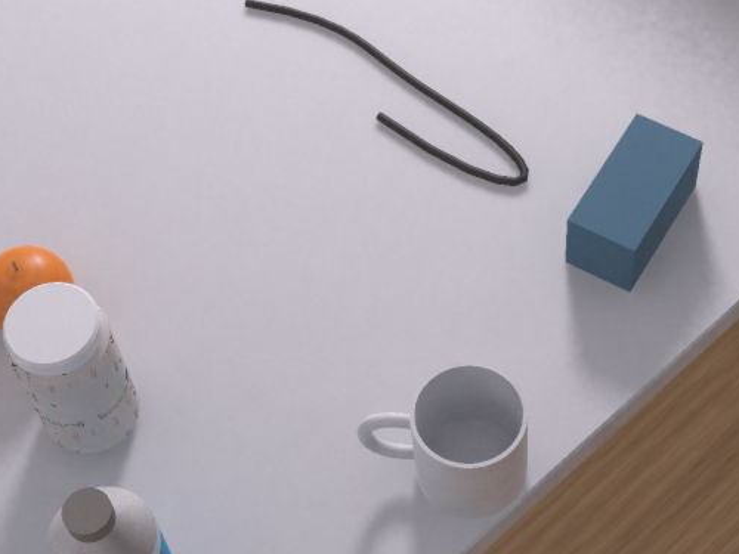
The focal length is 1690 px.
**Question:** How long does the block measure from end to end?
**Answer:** It's about 120 millimeters long.

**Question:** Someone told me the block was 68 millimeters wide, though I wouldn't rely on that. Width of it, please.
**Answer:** Around 62 millimeters, I'd say.

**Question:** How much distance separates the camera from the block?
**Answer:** Around 1178 millimeters.

